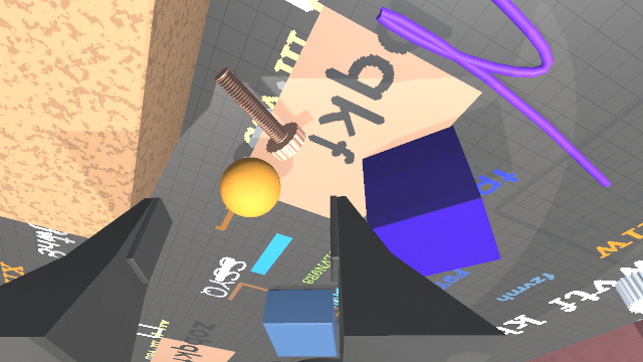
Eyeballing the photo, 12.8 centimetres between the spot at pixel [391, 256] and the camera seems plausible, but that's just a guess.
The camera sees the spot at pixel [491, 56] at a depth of 14.5 centimetres.
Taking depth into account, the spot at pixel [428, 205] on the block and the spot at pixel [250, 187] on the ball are 8 centimetres apart.
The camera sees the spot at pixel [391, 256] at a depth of 9.2 centimetres.
